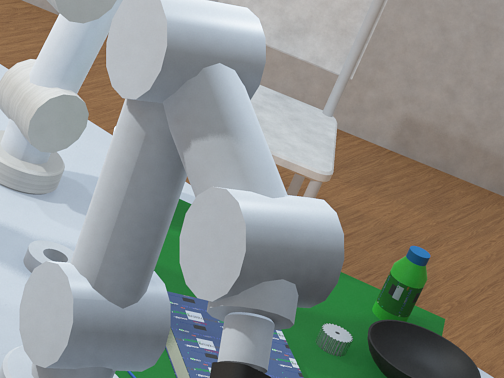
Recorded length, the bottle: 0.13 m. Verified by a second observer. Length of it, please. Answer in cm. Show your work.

Actual span ≈ 13.0 cm (as stated)
There's nothing to calculate: the length is 13.0 cm.
